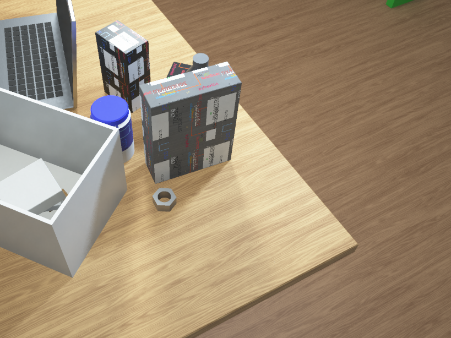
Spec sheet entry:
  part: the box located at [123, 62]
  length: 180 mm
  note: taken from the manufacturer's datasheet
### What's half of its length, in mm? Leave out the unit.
90

